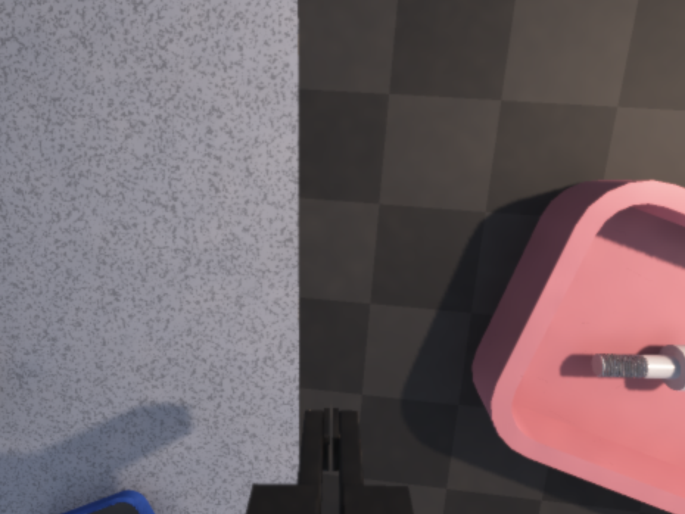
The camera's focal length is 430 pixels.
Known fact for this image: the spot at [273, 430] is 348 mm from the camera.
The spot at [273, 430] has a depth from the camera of 348 mm.
